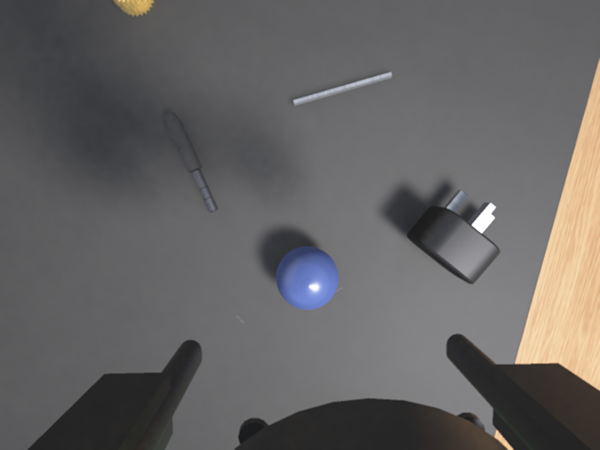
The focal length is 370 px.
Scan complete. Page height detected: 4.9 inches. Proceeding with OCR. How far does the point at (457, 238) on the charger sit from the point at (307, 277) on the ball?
3.5 inches.

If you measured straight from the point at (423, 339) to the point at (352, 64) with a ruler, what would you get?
7.6 inches.

